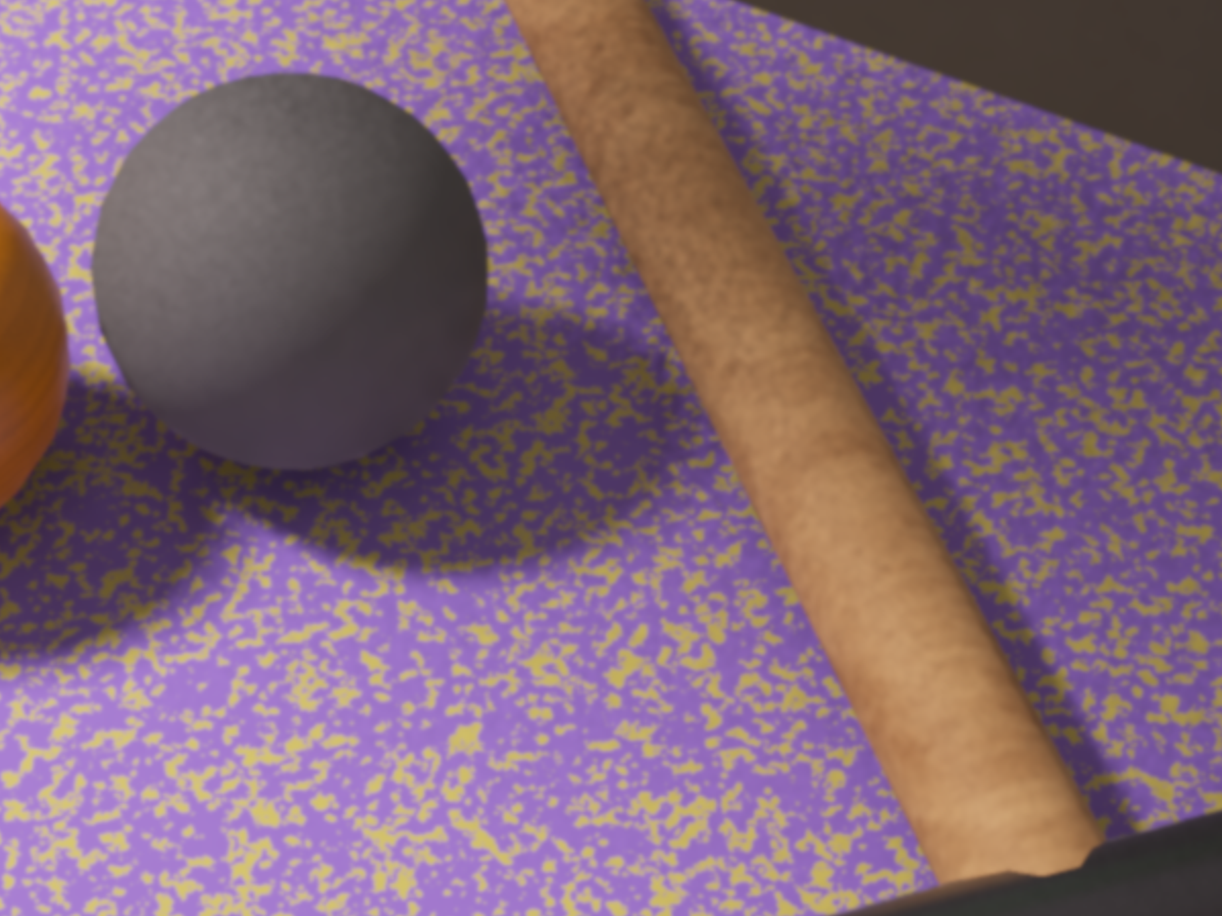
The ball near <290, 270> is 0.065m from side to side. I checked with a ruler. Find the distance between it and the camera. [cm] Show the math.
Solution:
True size = 6.5 cm (given)
Endpoints: (149, 129), (431, 410)
Size in the image = sqrt((431 - 149)^2 + (410 - 129)^2) = 398 px
Focal length ≈ 2850 px
Depth = focal length * true size / size in the image = 2850 * 6.5 / 398 = 46.5 cm
